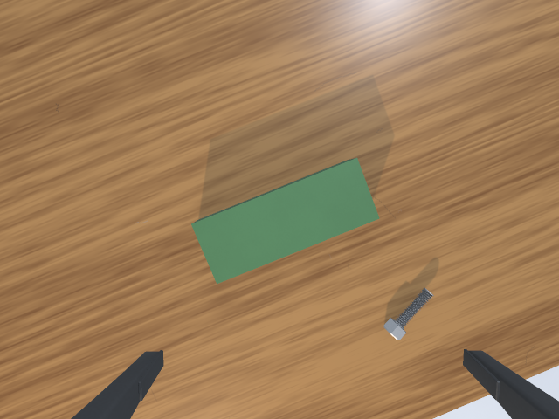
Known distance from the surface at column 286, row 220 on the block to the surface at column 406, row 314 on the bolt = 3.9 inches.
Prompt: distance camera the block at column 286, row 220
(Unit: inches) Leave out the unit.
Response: 7.4

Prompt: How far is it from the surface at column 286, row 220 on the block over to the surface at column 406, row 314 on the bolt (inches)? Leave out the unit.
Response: 3.9

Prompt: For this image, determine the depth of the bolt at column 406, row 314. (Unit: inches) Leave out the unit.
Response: 8.3

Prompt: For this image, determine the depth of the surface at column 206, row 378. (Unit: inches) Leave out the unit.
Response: 8.5

